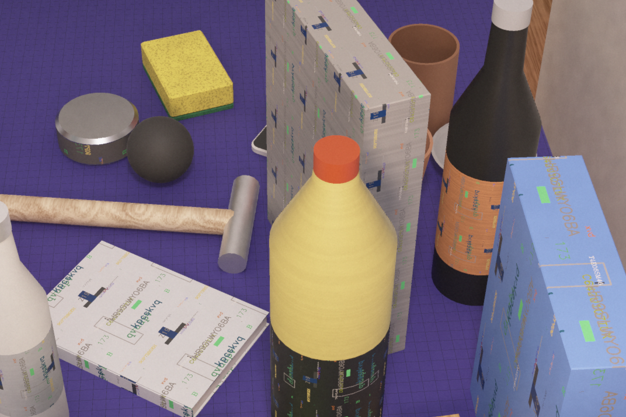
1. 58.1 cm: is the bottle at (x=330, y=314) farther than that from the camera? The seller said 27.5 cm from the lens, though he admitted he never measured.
yes
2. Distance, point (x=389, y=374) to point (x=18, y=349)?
The distance from point (x=389, y=374) to point (x=18, y=349) is 32.1 cm.
